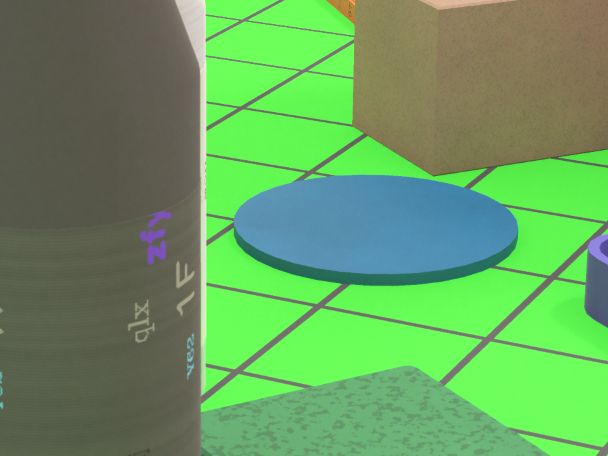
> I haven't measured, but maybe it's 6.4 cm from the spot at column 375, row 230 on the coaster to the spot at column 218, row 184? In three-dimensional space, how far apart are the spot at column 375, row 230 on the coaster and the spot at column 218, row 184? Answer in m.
Somewhere around 0.075 m.
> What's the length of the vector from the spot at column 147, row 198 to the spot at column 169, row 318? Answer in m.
I'd say 0.028 m.
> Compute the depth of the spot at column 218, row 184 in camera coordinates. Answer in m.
0.827 m or so.
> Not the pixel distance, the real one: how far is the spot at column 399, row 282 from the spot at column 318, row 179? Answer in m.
It's about 0.09 m.
